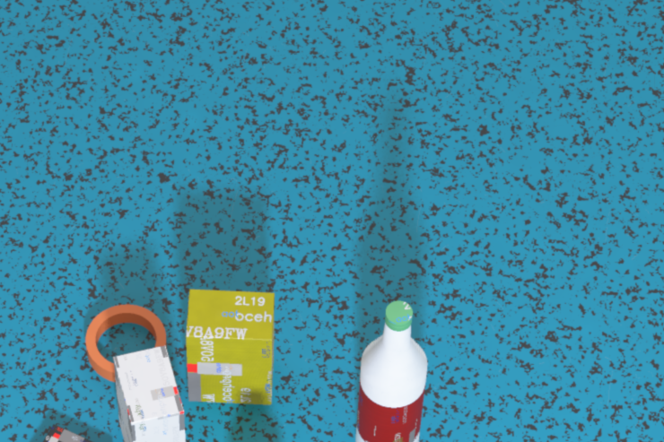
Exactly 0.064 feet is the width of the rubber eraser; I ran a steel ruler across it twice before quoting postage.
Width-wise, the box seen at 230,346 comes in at 0.3 feet.
